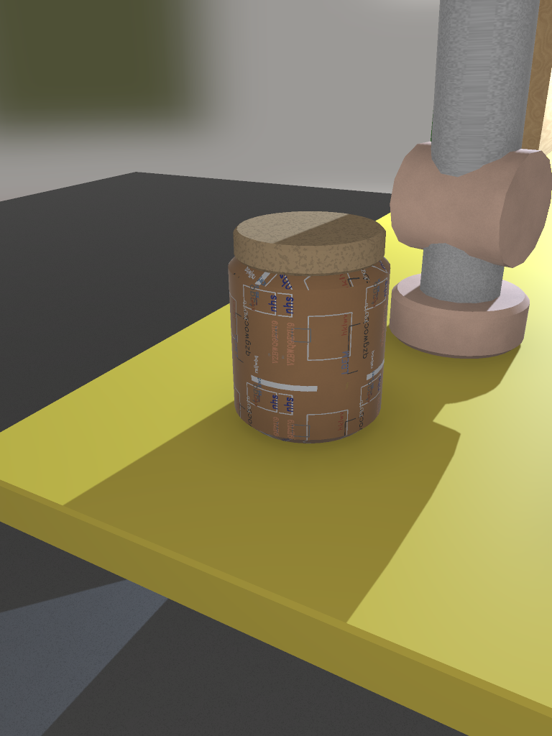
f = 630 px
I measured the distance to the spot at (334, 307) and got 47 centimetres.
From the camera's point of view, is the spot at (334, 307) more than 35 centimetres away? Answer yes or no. Yes
